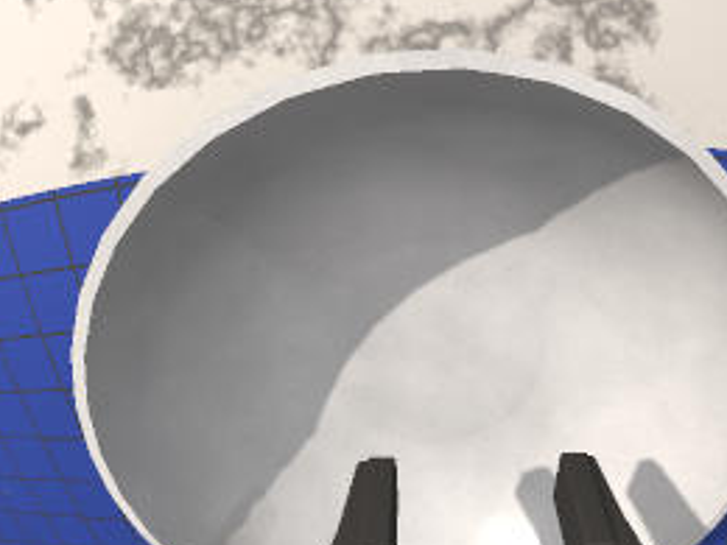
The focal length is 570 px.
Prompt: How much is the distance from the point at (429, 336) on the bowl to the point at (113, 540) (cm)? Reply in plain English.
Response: roughly 15.7 cm

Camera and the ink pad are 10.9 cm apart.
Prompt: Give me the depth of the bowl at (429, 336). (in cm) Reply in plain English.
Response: It's roughly 14.4 cm from the lens.

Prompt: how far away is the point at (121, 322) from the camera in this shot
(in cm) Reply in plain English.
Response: Estimated at 11.1 cm.

